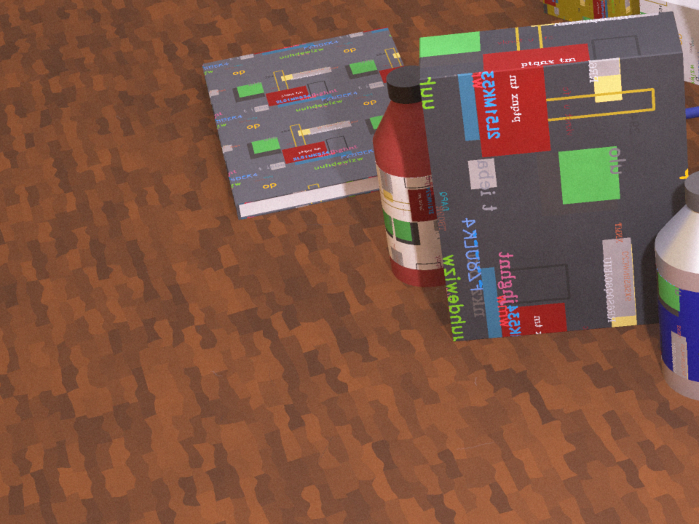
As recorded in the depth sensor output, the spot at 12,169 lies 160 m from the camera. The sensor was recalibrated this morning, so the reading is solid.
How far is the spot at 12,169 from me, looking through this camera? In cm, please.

About 159.8 centimeters, going by the photo. Is 160 m a typo?

